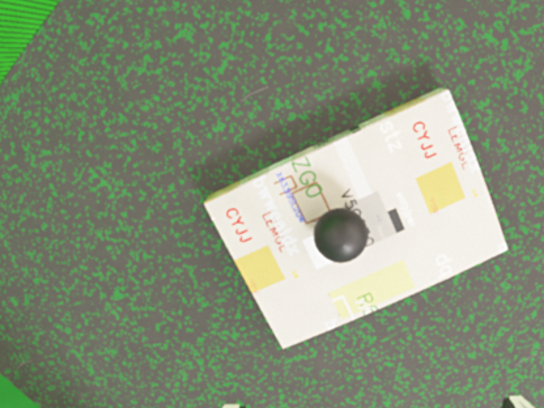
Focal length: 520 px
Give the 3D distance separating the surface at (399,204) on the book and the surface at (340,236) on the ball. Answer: About 62 millimeters
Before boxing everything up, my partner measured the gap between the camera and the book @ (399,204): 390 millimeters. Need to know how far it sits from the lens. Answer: 390 millimeters
